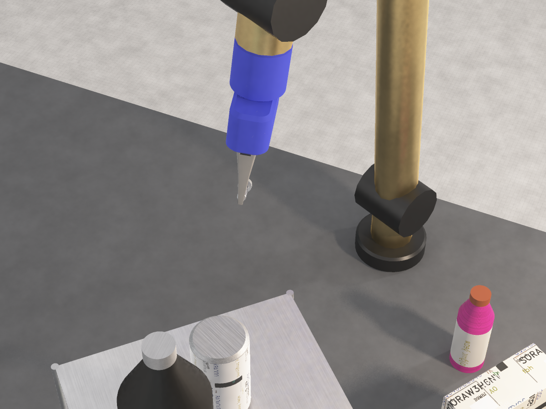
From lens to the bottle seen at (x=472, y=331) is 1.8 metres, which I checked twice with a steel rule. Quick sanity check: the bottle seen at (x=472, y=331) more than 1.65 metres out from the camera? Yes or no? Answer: Yes.
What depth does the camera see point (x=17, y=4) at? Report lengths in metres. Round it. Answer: 4.24 metres.
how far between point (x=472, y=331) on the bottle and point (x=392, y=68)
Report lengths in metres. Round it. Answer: 0.46 metres.
